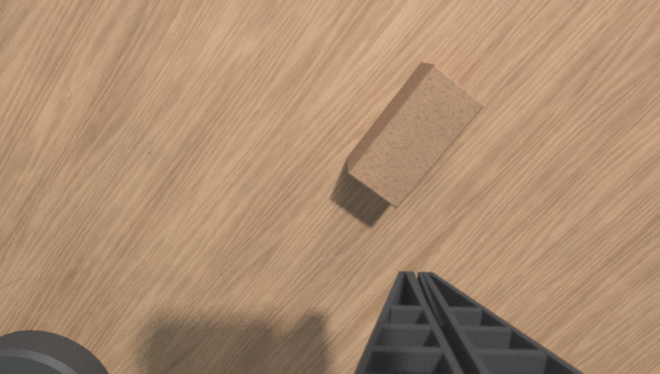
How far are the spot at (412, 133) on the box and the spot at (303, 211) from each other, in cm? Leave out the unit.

7.9

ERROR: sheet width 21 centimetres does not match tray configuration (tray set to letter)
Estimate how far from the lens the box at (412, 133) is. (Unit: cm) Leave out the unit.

18.9

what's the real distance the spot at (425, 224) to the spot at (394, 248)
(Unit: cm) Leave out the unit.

2.2

